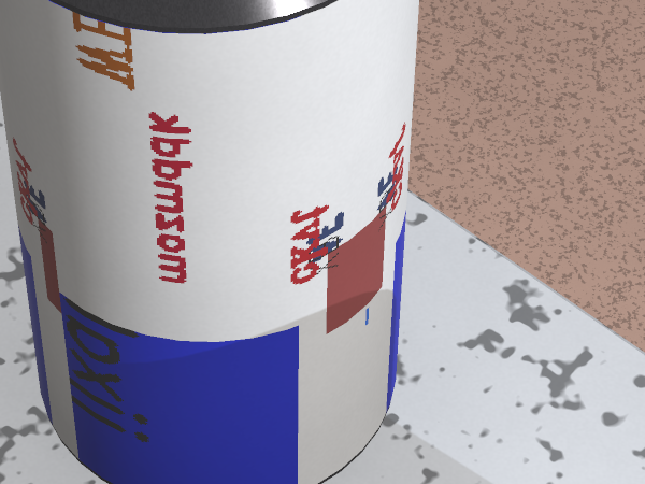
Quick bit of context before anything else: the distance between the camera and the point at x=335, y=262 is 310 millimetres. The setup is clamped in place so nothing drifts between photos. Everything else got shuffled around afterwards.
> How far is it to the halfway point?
155 millimetres
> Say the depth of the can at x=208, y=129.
~281 millimetres
